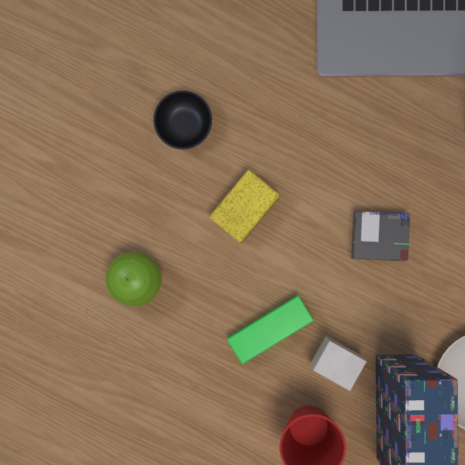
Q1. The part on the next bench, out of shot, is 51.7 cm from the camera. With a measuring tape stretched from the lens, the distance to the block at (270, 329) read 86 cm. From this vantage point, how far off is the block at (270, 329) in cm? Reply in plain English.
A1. 86 cm, going by the figure you gave.

